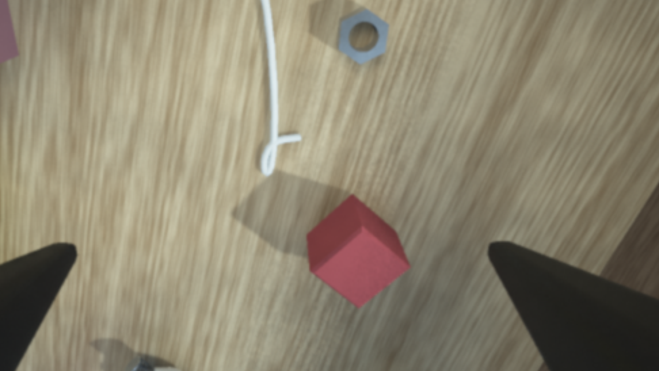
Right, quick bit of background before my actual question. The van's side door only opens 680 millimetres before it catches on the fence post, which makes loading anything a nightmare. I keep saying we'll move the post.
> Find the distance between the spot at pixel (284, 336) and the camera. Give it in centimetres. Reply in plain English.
27.4cm.
